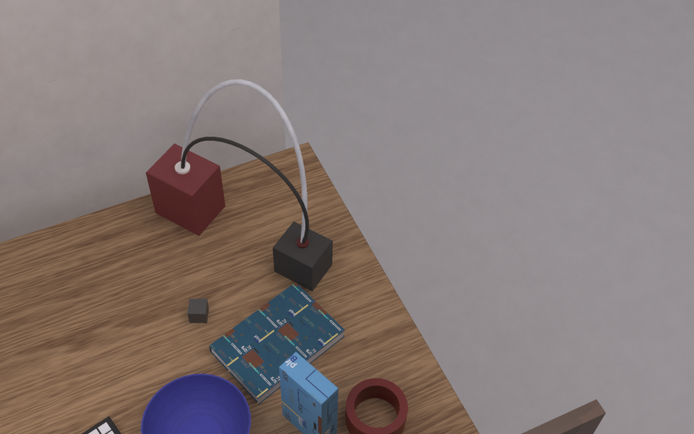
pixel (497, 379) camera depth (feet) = 7.4
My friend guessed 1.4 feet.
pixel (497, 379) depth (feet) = 7.4
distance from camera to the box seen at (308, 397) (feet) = 4.4
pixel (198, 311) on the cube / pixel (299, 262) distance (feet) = 0.7
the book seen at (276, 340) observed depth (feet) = 5.1
